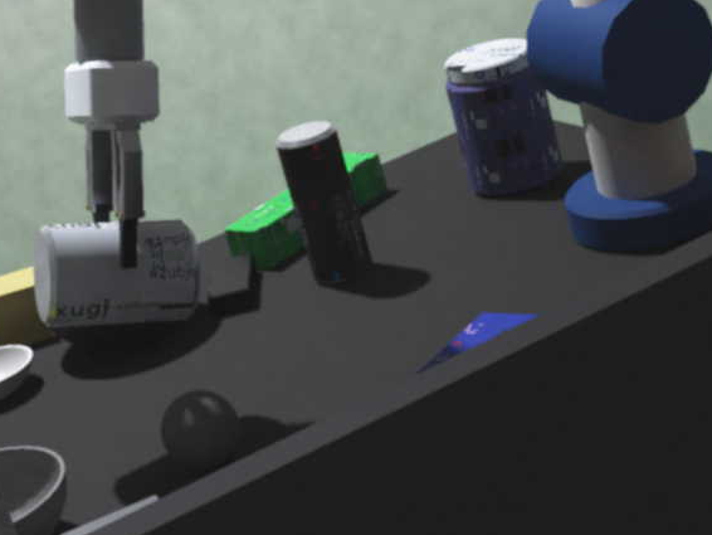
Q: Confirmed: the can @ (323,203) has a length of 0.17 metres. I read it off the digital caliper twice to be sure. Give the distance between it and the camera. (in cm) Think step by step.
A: Real span = 17.0 cm, as given
Edge pixels: (302, 125), (347, 282)
Apparent span = √((347 - 302)² + (282 - 125)²) = 163 px
Focal length ≈ 1780 px
Depth = focal length × real span / apparent span = 1780 × 17.0 / 163 = 185.6 cm
